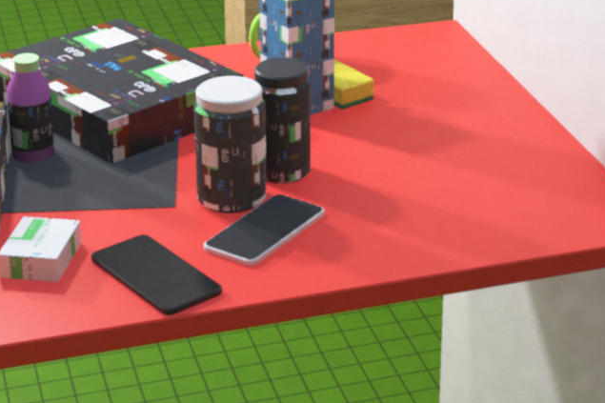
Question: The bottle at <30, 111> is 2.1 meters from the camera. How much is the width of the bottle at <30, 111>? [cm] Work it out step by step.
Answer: Distance ≈ 210.0 cm (your figure)
Endpoints: (8, 109), (50, 106)
Apparent span = √((50 − 8)² + (109 − 106)²) = 42 px
Focal length ≈ 1570 px
Physical span = distance × apparent span / focal length = 210.0 × 42 / 1570 = 5.6 cm
